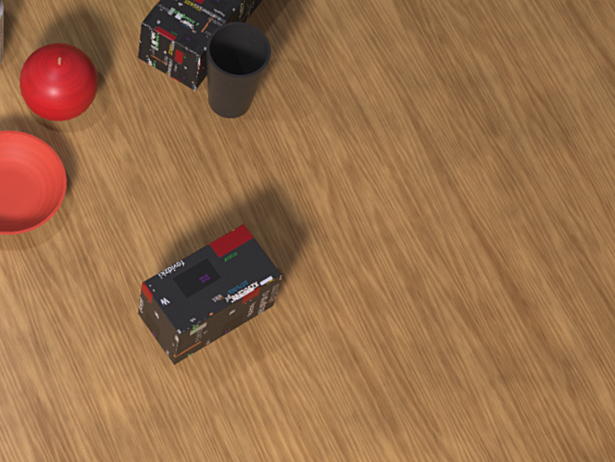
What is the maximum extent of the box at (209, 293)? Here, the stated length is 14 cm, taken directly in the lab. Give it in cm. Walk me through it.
True size = 14.0 cm (your figure)
Answer: 14.0 cm
